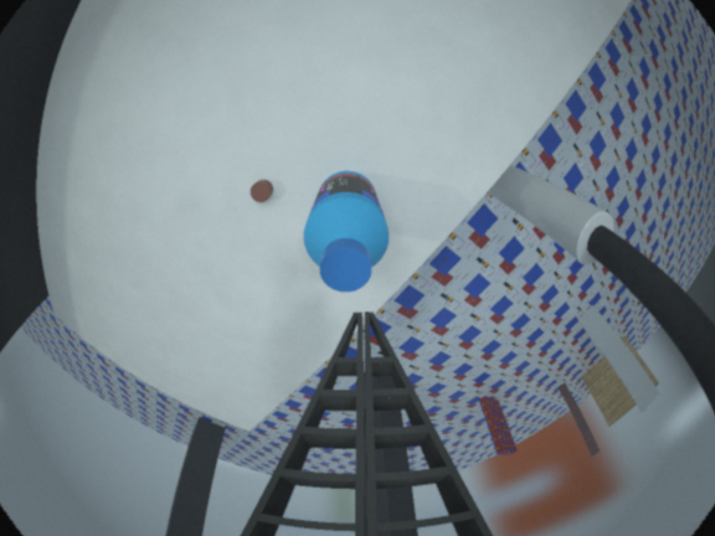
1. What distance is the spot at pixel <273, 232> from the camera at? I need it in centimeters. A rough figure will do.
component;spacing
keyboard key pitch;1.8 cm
29 cm
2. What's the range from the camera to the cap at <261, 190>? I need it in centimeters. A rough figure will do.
25 cm
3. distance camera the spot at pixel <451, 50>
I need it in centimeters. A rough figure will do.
19 cm
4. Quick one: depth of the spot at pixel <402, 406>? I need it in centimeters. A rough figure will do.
8 cm
